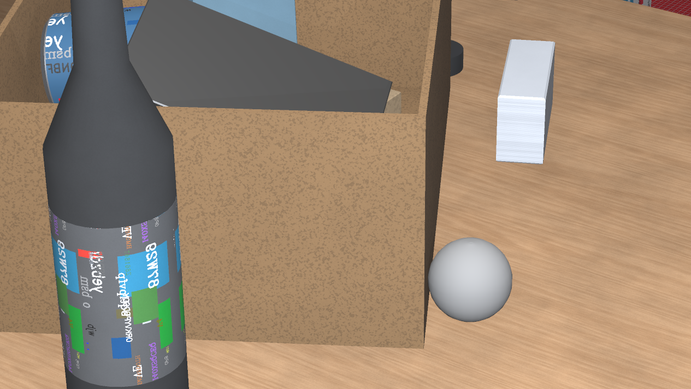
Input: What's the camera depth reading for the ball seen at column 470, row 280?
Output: about 48.4 inches
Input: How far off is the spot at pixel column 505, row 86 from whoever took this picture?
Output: about 57.3 inches
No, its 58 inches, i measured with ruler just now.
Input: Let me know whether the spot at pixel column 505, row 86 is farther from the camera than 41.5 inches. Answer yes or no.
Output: yes
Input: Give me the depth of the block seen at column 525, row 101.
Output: about 57.3 inches
